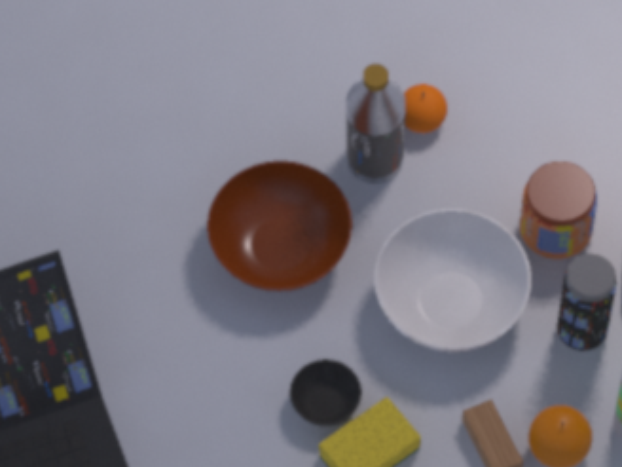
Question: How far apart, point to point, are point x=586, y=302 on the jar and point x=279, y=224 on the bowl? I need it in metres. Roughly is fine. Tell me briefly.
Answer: approx 0.4 m

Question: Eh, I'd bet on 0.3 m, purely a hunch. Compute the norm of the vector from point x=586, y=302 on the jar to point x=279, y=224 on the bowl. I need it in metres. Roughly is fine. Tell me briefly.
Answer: About 0.4 m, straight-line.

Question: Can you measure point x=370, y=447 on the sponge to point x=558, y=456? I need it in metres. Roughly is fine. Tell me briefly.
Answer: Just about 0.2 m.

